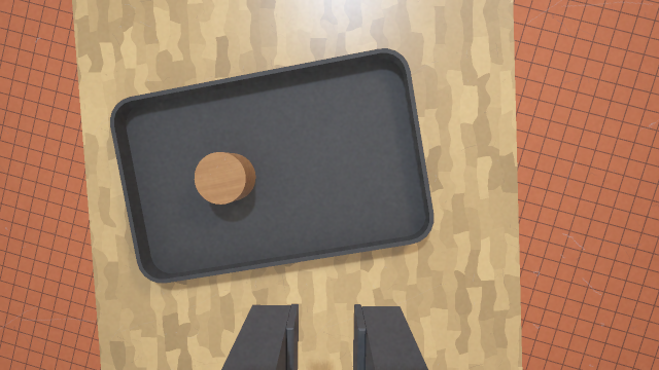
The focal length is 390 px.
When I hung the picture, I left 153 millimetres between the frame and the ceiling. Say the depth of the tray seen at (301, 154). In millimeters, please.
273
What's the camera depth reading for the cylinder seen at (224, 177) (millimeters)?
250
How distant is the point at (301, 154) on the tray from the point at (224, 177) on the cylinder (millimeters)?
54
